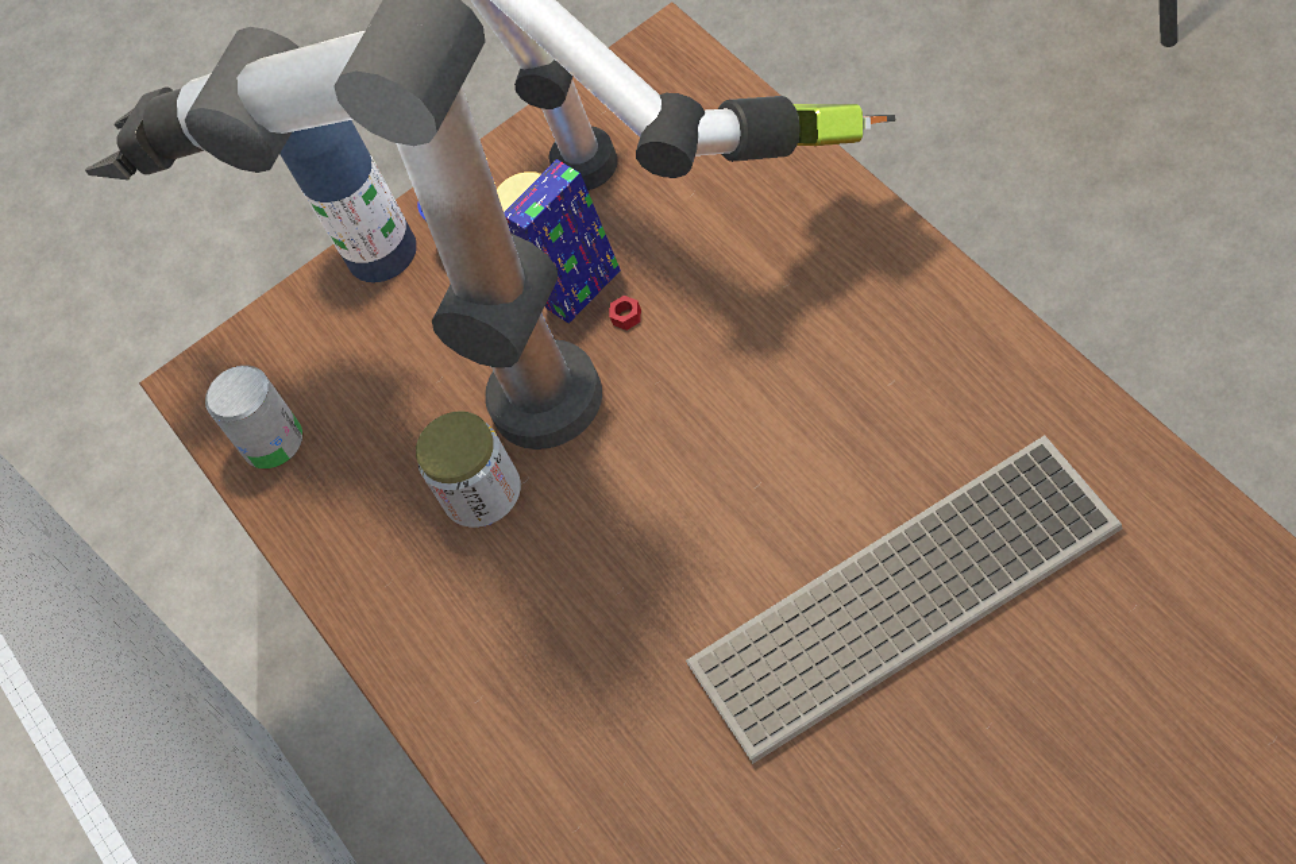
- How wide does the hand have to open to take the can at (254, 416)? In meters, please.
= 0.07
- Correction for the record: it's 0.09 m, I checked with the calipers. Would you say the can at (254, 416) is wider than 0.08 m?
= Yep.
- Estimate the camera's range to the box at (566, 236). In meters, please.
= 2.77
